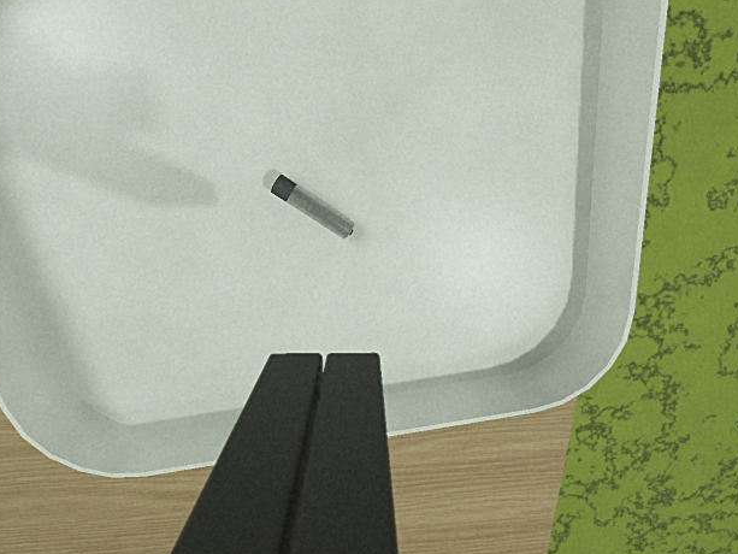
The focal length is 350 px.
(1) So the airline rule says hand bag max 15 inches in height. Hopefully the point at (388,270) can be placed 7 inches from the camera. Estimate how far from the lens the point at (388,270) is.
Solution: 8 inches
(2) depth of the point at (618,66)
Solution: 7 inches
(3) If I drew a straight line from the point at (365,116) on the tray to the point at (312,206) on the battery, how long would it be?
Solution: 2 inches
